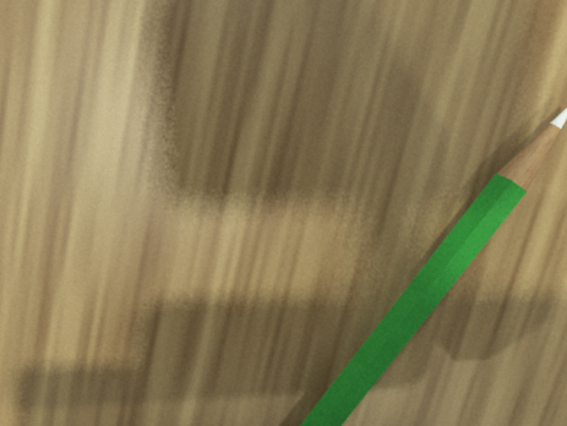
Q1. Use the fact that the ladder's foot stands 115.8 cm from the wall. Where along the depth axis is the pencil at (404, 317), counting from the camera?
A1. 9.1 cm

